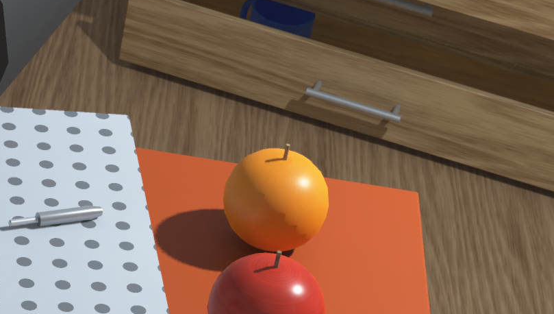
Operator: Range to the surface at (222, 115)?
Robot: 2734 mm
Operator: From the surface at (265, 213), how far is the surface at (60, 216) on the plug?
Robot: 121 mm
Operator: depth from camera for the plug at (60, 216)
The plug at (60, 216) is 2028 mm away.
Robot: 2028 mm
